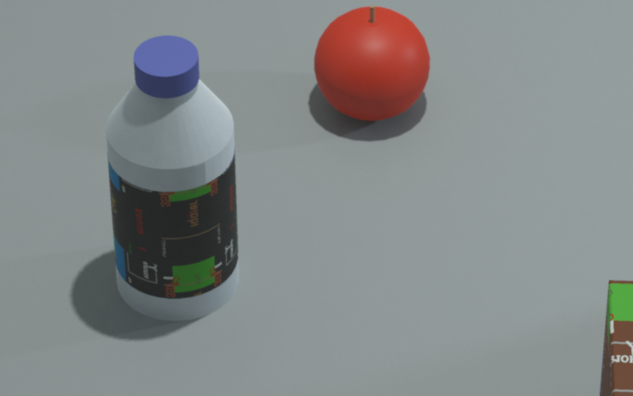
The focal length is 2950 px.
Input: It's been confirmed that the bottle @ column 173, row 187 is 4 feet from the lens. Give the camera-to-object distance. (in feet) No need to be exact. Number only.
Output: 4
